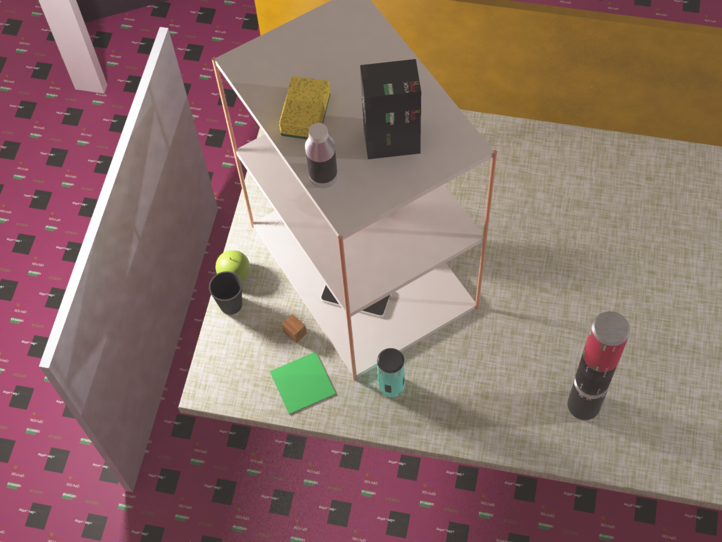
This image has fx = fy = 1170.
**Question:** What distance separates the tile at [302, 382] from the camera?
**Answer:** 240 cm

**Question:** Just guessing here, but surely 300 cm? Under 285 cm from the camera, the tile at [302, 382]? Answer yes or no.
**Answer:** Yes

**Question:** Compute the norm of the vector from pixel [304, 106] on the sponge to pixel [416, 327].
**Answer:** 65 cm

